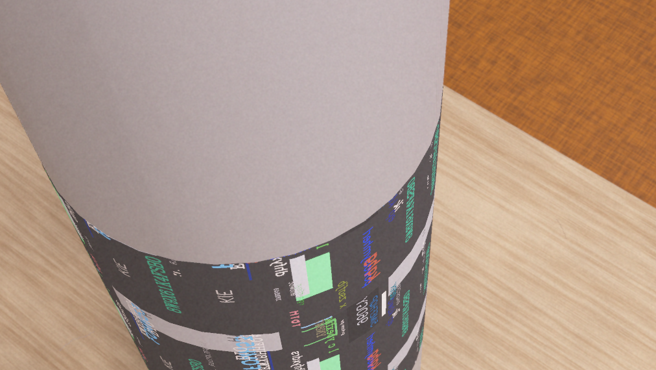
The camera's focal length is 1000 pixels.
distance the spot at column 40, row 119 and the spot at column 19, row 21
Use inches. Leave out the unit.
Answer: 1.2
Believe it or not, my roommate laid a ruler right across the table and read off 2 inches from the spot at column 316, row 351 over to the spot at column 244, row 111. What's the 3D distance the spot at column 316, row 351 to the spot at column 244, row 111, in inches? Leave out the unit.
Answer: 2
